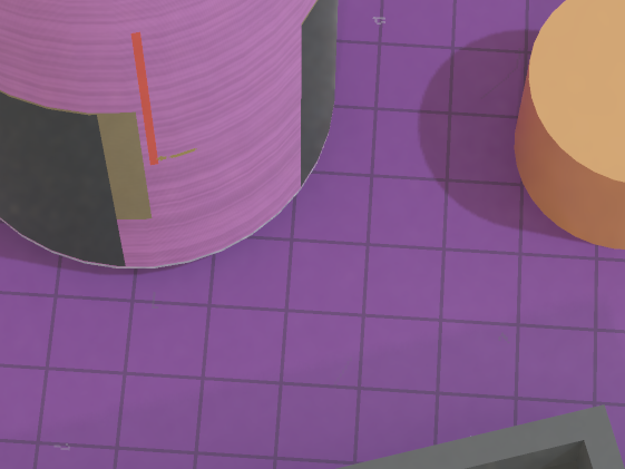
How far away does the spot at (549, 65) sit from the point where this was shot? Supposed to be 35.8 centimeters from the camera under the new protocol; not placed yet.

34.4 centimeters.

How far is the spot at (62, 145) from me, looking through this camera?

31.2 centimeters.

